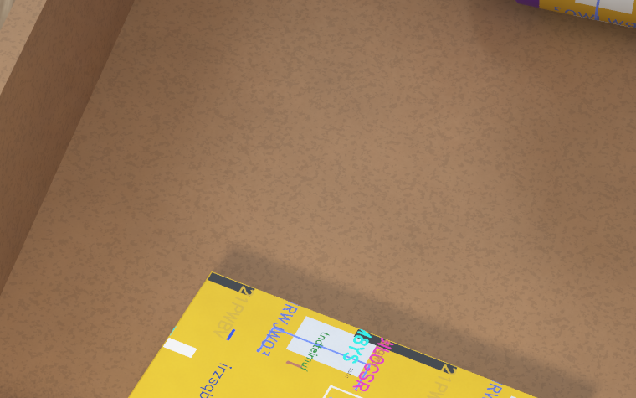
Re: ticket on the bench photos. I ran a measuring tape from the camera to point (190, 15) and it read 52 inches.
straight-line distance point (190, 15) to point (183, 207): 5.2 inches.
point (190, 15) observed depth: 52 inches.
